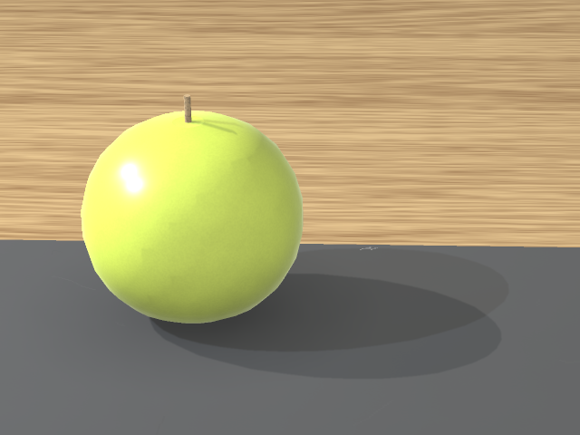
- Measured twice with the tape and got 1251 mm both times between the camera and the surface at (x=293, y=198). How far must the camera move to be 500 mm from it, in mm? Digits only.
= 751
